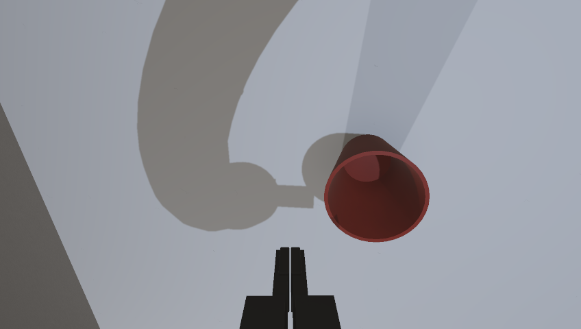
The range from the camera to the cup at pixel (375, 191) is 0.3 meters.
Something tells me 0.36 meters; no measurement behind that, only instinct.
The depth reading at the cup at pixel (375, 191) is 0.3 meters.
